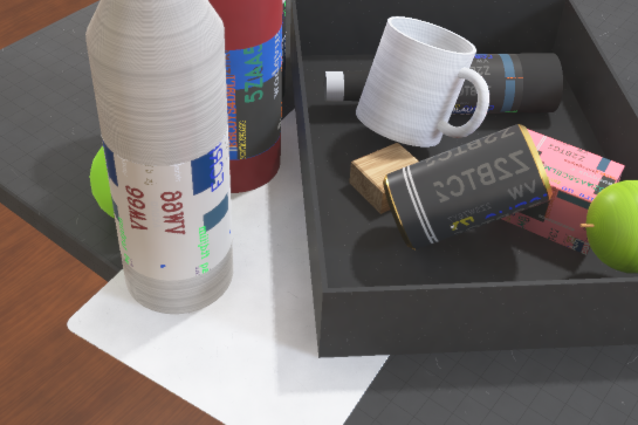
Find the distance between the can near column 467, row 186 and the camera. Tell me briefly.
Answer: About 661 mm from the camera.
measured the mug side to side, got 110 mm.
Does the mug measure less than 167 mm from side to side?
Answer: yes
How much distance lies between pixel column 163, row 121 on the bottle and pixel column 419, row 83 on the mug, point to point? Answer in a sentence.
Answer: I get 275 mm.
